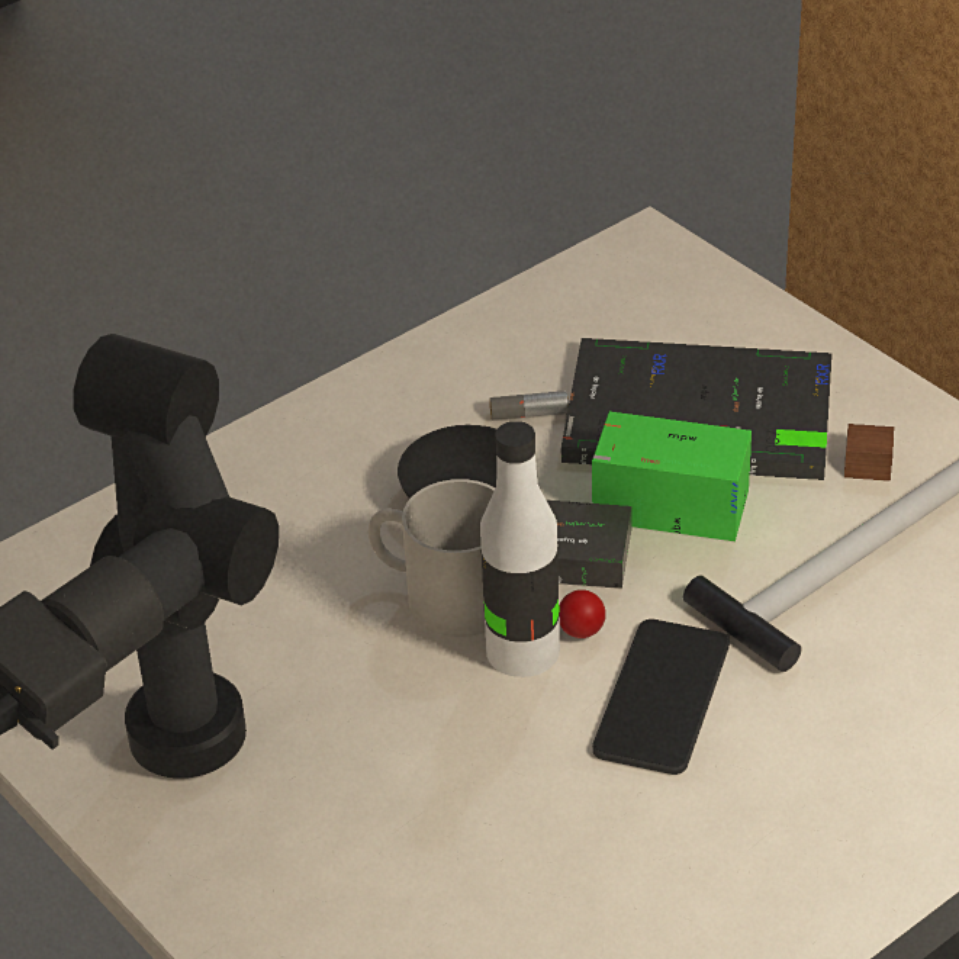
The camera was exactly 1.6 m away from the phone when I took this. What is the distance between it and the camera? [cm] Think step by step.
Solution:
Distance from the camera = 160.0 cm (as stated)
Answer: 160.0 cm
